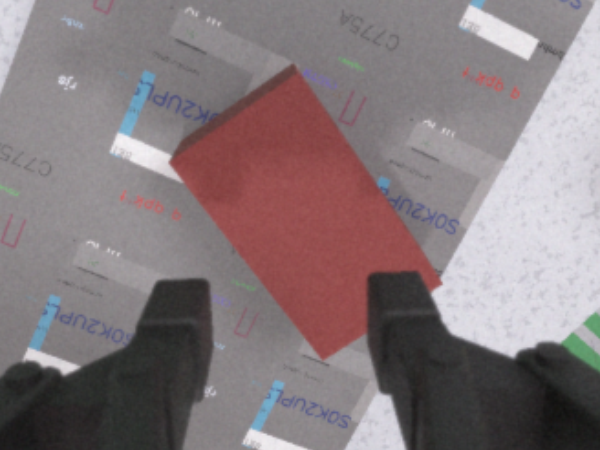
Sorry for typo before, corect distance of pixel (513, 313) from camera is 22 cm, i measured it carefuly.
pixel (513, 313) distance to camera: 22 cm
